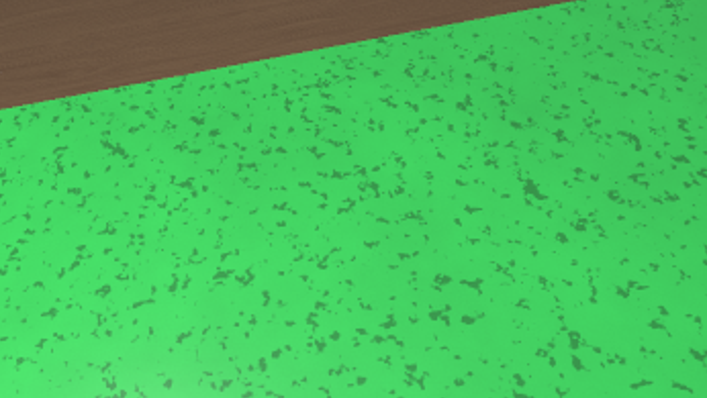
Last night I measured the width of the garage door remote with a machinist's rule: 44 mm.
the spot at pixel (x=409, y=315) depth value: 214 mm
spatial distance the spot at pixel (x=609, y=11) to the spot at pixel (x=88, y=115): 273 mm
